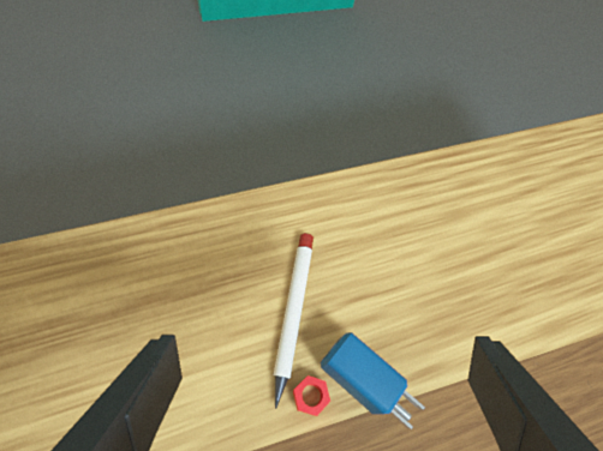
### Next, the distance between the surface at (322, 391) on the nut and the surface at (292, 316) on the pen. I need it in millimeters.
48 millimetres

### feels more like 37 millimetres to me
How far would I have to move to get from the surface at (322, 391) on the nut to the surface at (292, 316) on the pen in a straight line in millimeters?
48 millimetres

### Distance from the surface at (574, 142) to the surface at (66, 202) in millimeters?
1208 millimetres

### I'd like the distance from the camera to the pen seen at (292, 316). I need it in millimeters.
241 millimetres

